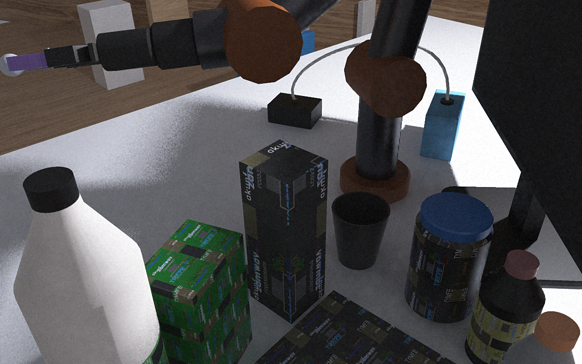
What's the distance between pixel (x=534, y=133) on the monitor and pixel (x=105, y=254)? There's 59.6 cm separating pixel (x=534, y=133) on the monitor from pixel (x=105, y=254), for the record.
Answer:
59.6 cm
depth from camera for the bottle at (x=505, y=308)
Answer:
52.3 cm
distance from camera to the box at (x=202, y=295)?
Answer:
47 cm
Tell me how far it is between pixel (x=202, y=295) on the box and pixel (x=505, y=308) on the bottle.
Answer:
31.9 cm
